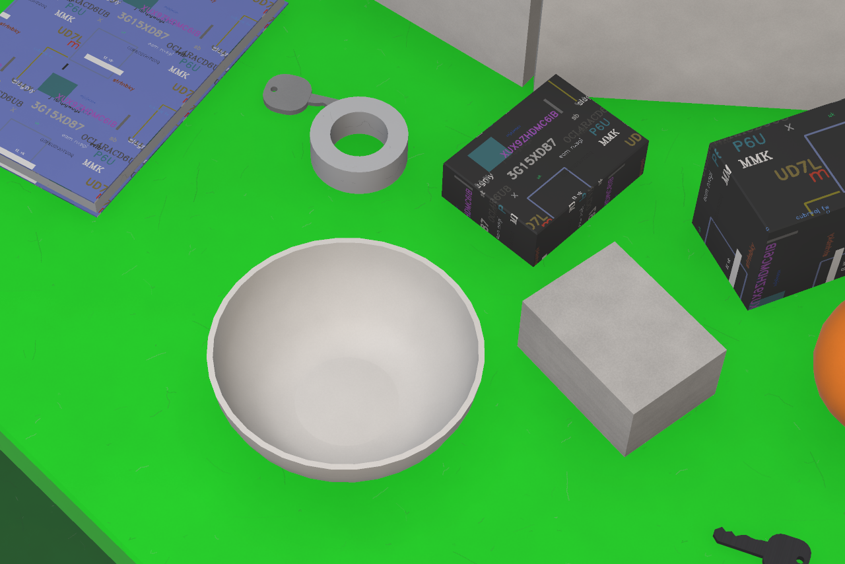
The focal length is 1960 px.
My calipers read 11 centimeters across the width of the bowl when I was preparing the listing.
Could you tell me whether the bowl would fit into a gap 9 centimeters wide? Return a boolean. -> False
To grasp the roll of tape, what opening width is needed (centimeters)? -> About 4 centimeters.
